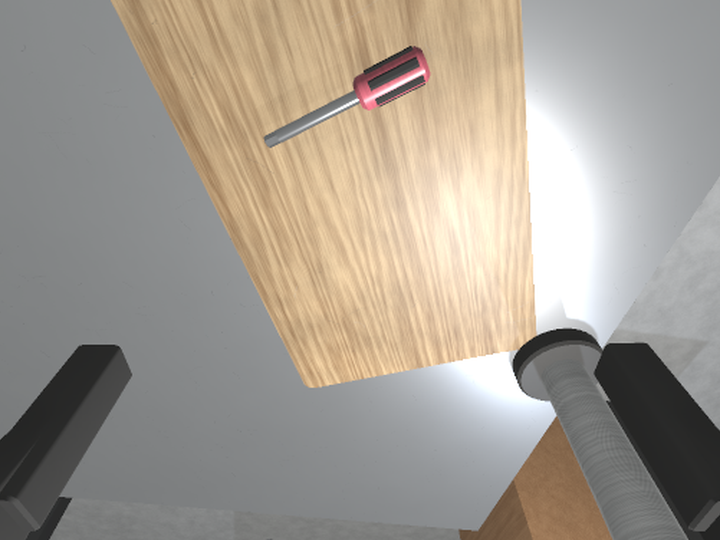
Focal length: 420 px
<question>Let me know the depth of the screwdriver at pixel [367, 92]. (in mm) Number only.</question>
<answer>274</answer>
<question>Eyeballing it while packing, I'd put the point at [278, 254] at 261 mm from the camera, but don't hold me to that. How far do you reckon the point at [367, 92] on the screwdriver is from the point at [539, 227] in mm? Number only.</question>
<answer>188</answer>
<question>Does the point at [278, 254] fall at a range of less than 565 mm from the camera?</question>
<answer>yes</answer>
